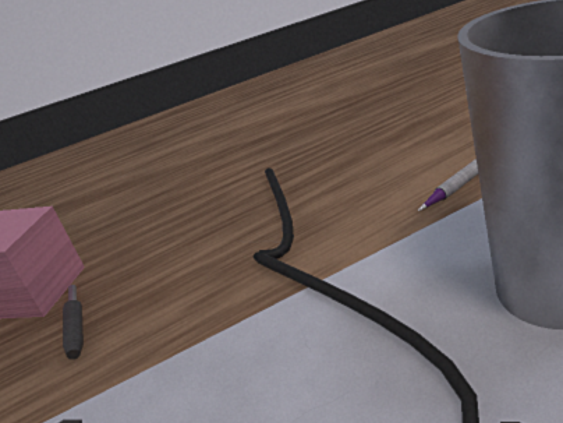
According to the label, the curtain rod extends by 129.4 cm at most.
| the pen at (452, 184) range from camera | 28.9 cm |
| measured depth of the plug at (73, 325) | 25.9 cm |
